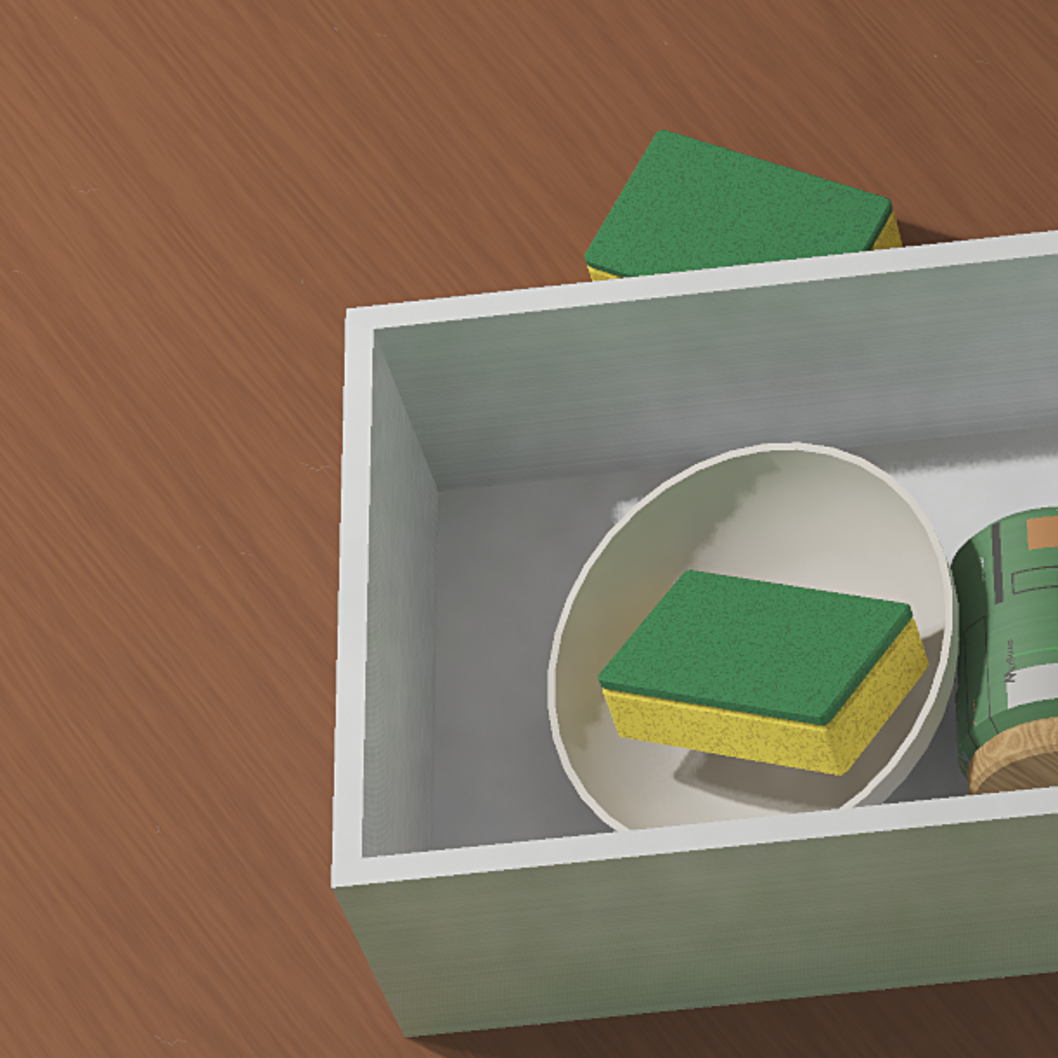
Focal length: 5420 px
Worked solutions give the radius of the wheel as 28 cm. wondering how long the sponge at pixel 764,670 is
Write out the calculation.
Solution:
Distance from the camera ≈ 208.3 cm
Edge pixels: (622, 647), (904, 694)
Apparent span = √((904 - 622)² + (694 - 647)²) = 286 px
True span = distance from the camera × apparent span / focal length = 208.3 × 286 / 5420 = 11.0 cm
